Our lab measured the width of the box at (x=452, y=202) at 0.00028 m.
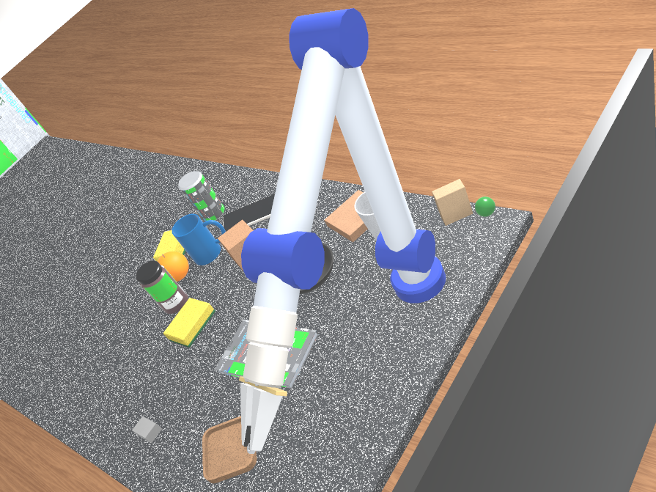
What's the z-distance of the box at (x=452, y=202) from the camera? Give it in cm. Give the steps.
0.00028 m can't be right, so I'll go by the picture.
Actual size ≈ 6.1 cm
Endpoints: (438, 208), (466, 195)
Apparent size = √((466 - 438)² + (208 - 195)²) = 31 px
Focal length ≈ 650 px
Depth = focal length × actual size / apparent size = 650 × 6.1 / 31 = 127.9 cm
